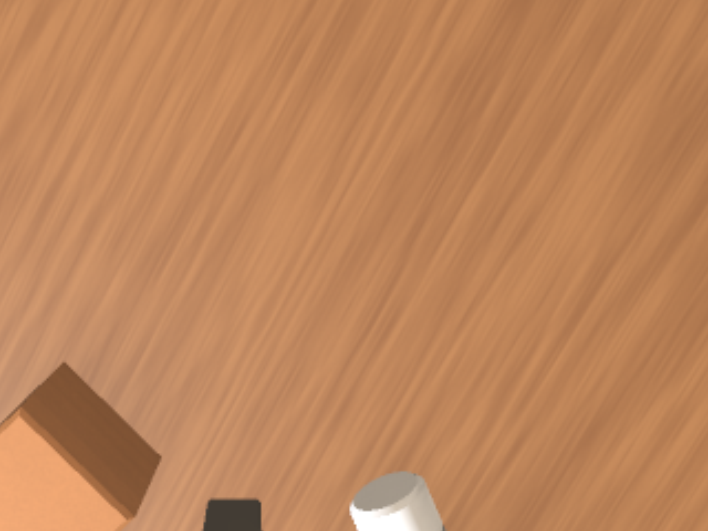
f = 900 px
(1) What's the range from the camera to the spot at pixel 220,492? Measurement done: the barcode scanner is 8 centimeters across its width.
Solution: 17 centimeters
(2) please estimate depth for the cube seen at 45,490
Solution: 14 centimeters
